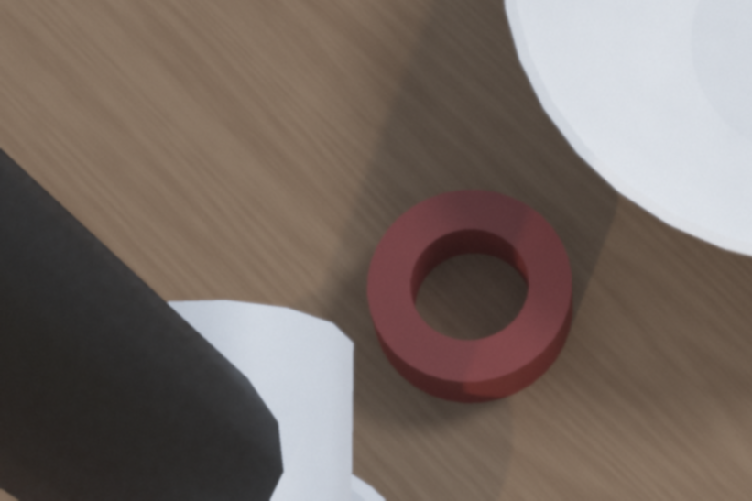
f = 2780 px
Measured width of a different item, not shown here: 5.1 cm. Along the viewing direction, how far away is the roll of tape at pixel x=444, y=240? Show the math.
Real size ≈ 5.5 cm
Opposite edges: (367, 296), (572, 296)
Size in the image = 572 - 367 = 205 px
Distance = focal length * real size / size in the image = 2780 * 5.5 / 205 = 74.6 cm
